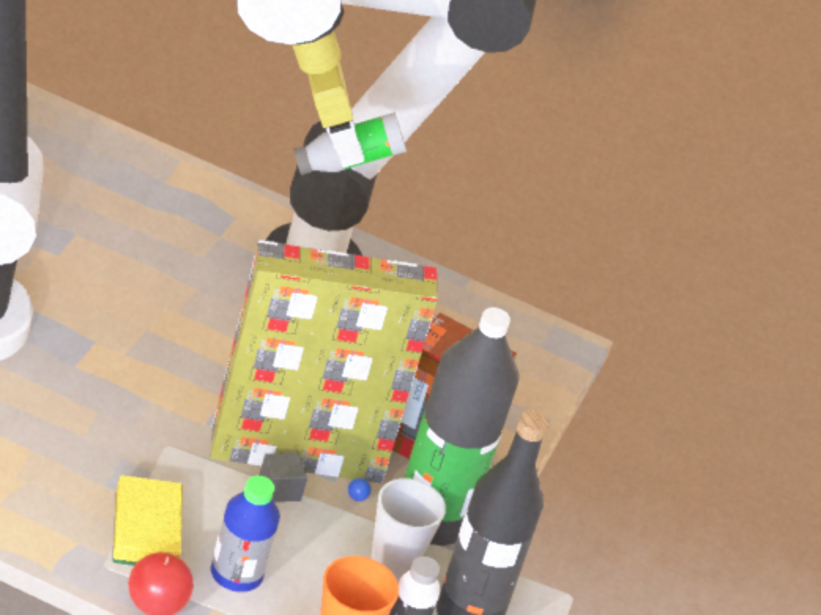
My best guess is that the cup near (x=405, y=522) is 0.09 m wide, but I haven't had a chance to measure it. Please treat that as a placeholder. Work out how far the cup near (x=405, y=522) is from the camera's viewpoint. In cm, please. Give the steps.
Actual span ≈ 6.6 cm
Endpoints: (377, 513), (431, 540)
Span in the image = √((431 − 377)² + (540 − 513)²) = 60 px
Focal length ≈ 3470 px
Distance from the camera = focal length × actual span ÷ span in the image = 3470 × 6.6 ÷ 60 = 381.7 cm
